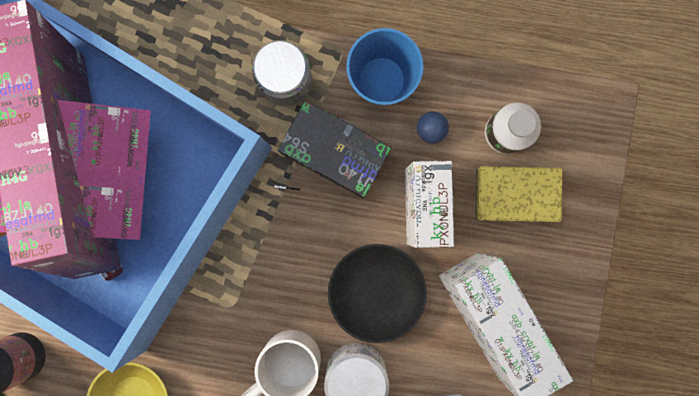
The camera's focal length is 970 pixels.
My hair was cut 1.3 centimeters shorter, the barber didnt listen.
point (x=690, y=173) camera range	203.8 centimeters
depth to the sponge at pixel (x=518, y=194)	119.2 centimeters
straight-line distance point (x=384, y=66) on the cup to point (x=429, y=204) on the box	24.2 centimeters
